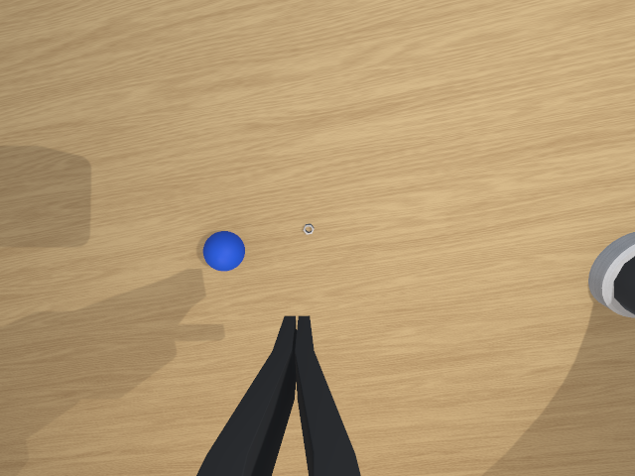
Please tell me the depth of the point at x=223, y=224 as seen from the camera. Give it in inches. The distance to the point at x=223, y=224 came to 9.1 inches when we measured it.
From what you told me, 9.1 inches.

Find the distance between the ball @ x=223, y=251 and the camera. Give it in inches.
It's 8.2 inches away.

